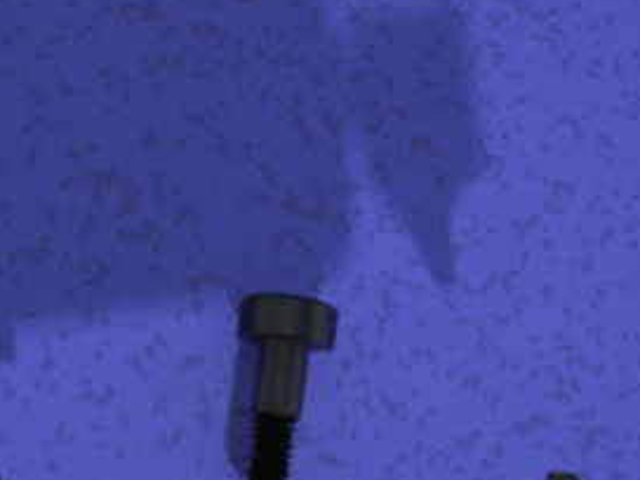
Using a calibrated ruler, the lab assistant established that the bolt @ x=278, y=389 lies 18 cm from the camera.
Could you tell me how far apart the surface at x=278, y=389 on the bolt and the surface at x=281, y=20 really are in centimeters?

10.3

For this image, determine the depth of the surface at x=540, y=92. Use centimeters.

23.4

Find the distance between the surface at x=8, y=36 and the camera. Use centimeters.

20.7

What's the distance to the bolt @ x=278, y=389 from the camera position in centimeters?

18

